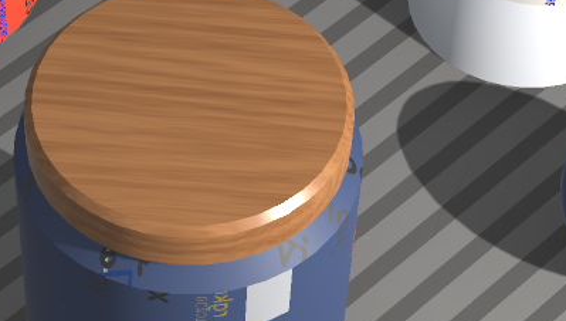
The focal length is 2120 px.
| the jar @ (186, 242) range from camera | 49.8 centimeters |
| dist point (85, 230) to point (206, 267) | 3 centimeters |
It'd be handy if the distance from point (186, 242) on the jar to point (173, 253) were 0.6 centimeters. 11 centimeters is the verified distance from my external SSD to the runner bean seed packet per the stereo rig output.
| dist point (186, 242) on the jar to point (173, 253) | 0.5 centimeters |
